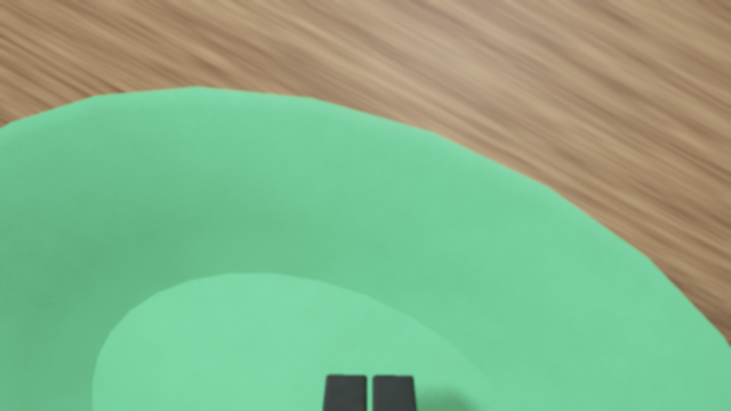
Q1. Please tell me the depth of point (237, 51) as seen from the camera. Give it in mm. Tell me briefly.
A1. Looks like 103 mm.

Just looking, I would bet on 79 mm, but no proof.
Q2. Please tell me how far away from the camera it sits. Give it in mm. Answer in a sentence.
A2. The depth is 103 mm.

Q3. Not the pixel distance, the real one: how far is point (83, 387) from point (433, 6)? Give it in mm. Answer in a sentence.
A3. It's about 135 mm.

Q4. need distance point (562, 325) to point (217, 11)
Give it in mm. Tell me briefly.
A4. Straight line: 87 mm.

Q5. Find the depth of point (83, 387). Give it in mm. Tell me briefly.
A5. Depth: 147 mm.

